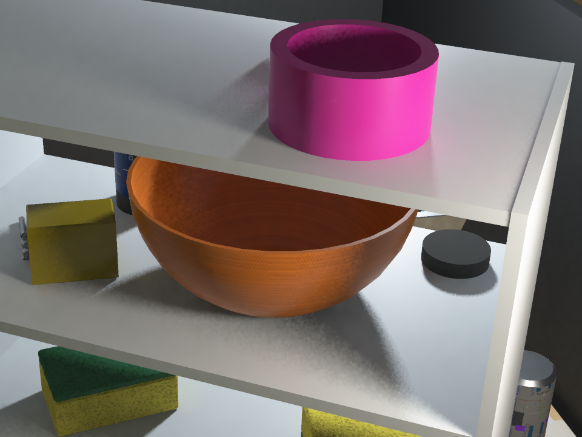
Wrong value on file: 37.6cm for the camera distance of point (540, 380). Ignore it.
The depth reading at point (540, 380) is 94.4cm.
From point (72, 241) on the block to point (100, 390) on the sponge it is 14.7cm.
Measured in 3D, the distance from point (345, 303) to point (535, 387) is 29.2cm.
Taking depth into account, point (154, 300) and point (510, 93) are 27.3cm apart.
